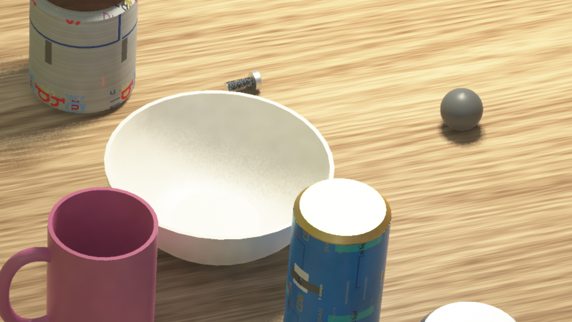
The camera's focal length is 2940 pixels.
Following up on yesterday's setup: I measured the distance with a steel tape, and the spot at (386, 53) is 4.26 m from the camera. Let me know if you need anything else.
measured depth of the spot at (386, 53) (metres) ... 4.26
